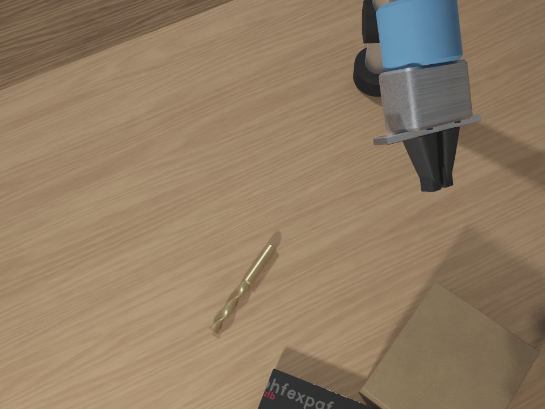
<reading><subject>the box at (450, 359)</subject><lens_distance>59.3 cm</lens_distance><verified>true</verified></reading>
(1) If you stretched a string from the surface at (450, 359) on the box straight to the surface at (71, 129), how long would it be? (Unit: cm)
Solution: 57.5 cm.
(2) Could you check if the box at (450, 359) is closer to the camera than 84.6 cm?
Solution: Yes.
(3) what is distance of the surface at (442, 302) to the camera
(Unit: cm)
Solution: 61.9 cm.
